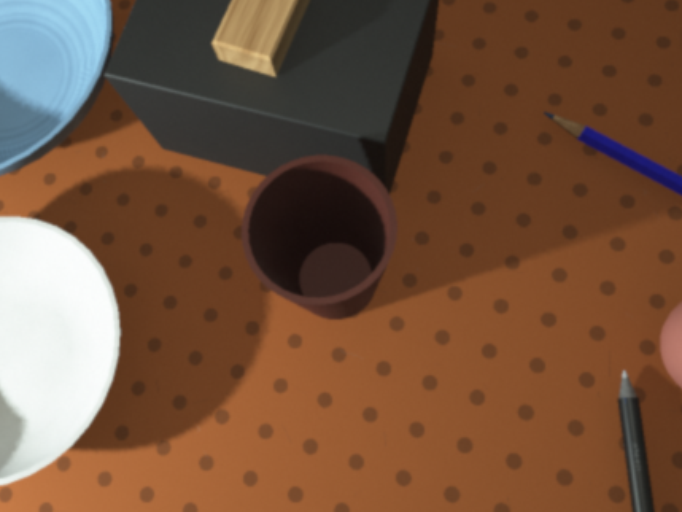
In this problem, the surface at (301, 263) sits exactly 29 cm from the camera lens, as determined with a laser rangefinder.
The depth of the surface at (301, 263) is 29 cm.
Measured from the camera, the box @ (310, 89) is 24.1 cm away.
